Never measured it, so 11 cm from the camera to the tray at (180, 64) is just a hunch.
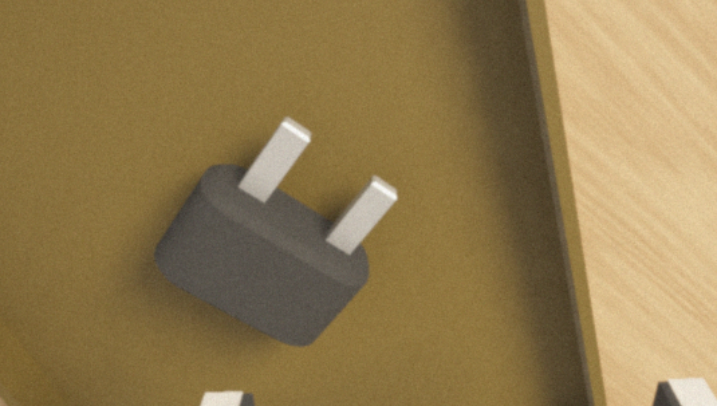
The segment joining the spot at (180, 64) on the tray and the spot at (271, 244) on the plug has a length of 4.2 cm.
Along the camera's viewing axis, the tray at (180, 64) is 13.8 cm out.
